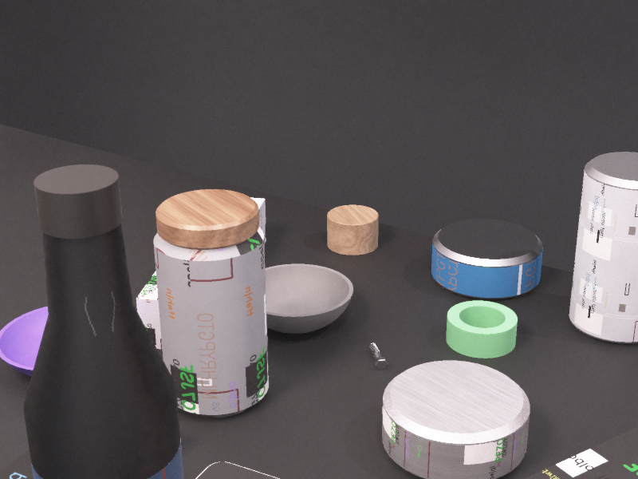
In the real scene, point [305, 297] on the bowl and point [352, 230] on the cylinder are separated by 0.095 metres, point to point.
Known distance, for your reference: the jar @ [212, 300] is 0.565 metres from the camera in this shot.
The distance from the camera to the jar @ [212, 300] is 0.565 metres.
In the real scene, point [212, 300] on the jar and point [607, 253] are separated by 0.259 metres, point to point.
